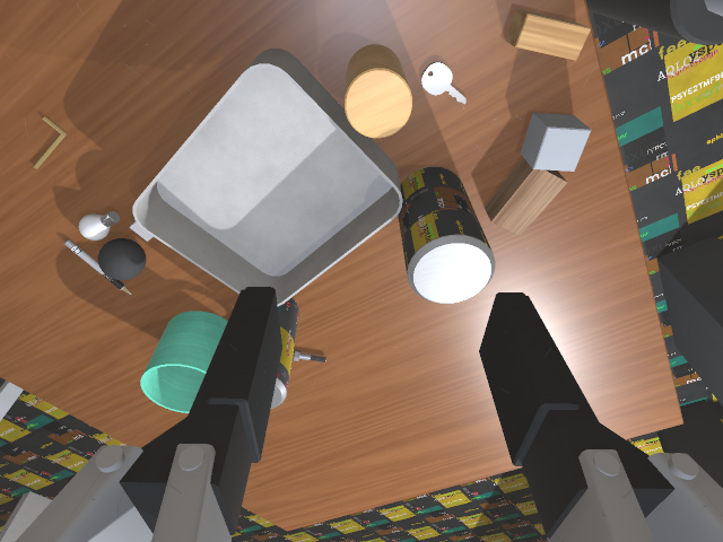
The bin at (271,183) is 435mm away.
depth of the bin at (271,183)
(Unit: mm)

435

